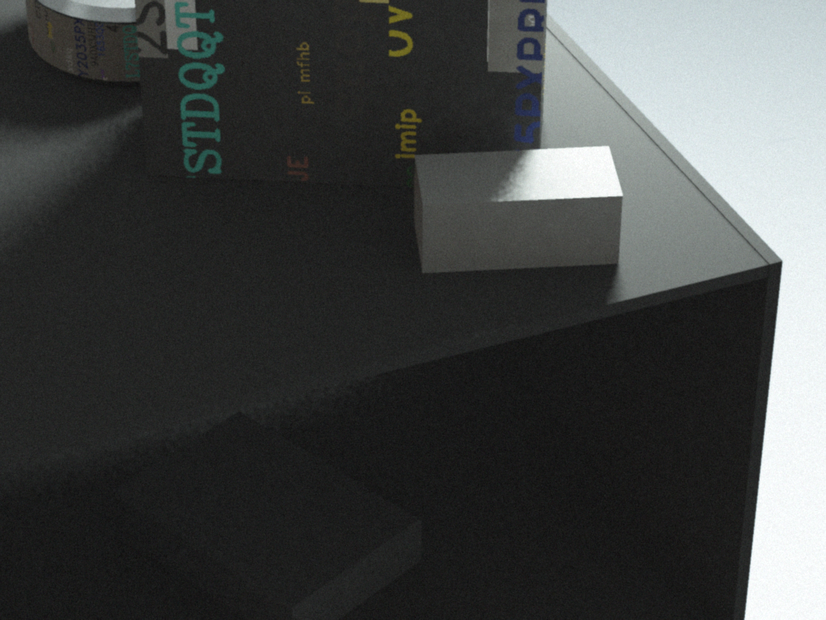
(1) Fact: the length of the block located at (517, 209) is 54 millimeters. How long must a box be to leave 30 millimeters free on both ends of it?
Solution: 114 millimeters.
